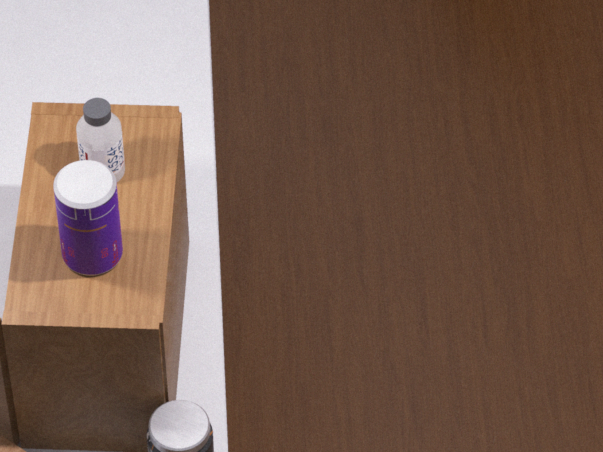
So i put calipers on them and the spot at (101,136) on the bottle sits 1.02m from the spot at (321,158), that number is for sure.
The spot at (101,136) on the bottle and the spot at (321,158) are 1.02m apart.
